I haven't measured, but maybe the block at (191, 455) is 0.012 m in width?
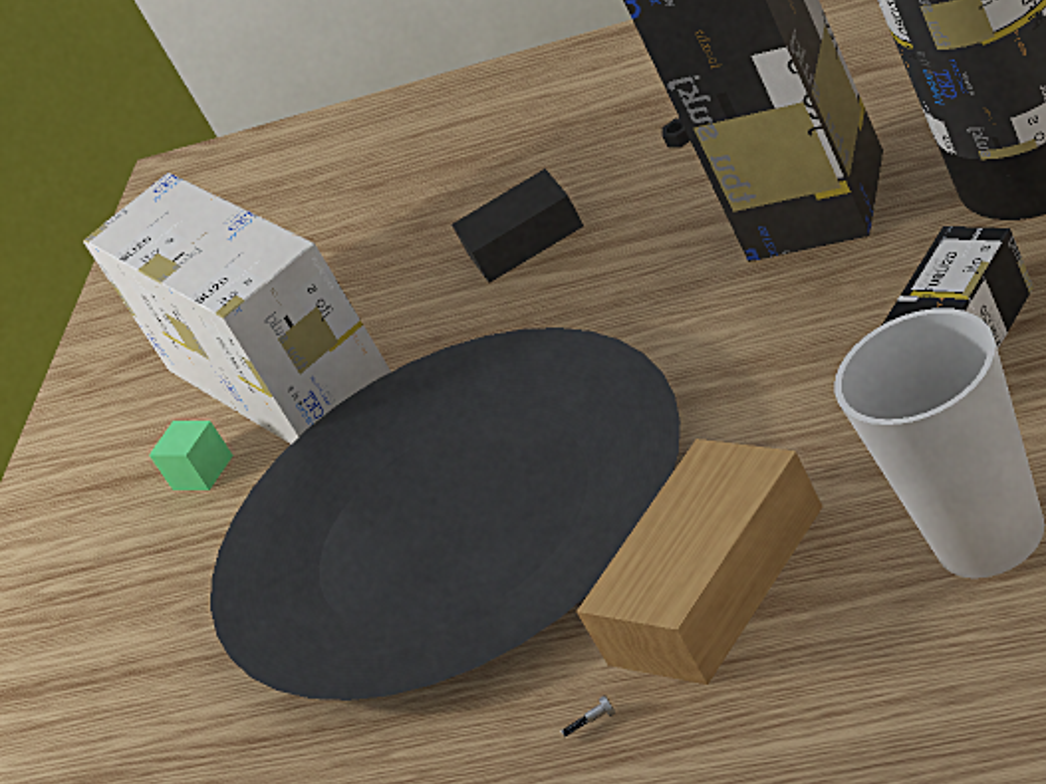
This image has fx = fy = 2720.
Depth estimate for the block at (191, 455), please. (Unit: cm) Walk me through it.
Actual size ≈ 3.8 cm
Endpoints: (162, 435), (219, 475)
Size in pixels = √((219 - 162)² + (475 - 435)²) = 70 px
Depth = focal length × actual size / size in pixels = 2720 × 3.8 / 70 = 147.7 cm
